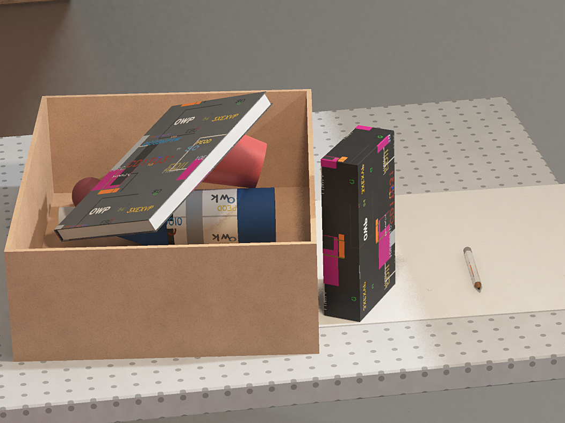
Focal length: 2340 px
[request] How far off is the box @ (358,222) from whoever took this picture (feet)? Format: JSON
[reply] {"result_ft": 7.5}
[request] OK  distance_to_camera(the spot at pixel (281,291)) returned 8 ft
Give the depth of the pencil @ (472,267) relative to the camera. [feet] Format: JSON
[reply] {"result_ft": 8.6}
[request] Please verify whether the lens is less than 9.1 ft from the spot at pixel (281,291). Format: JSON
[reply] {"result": true}
